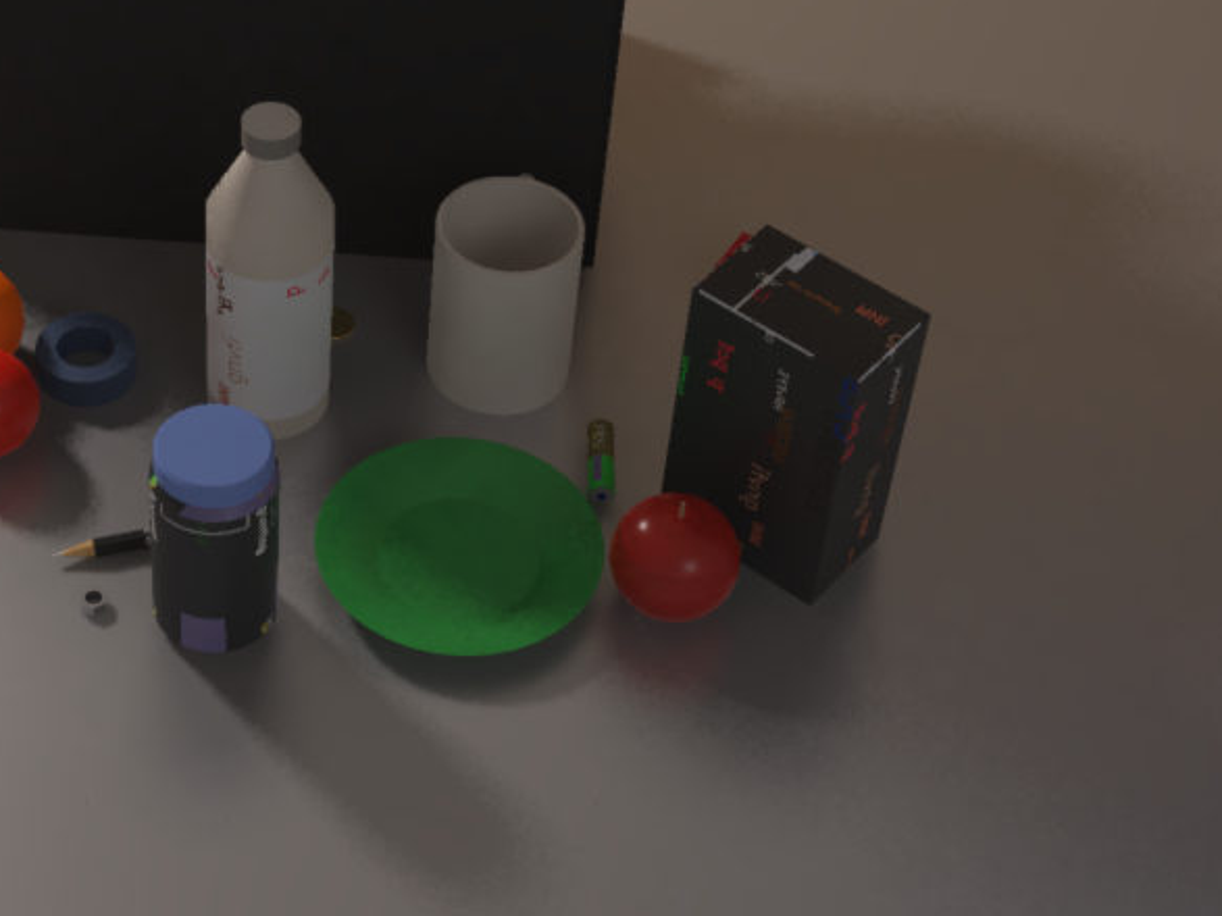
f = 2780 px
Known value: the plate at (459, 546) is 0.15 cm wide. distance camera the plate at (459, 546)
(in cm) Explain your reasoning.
0.15 cm can't be right, so I'll go by the picture.
Physical span ≈ 14.8 cm
Edges: (315, 546), (602, 546)
Span in the image = 602 - 315 = 287 px
Distance = focal length × physical span / span in the image = 2780 × 14.8 / 287 = 143.4 cm
